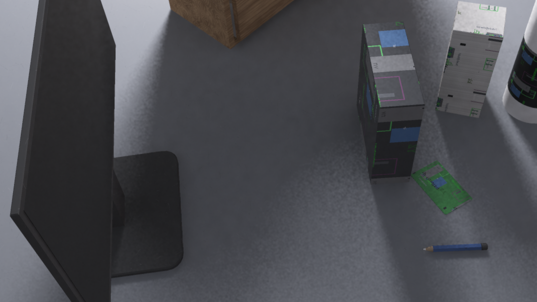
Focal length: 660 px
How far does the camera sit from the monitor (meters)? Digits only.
0.81
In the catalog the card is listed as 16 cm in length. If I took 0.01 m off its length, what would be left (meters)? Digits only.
0.15
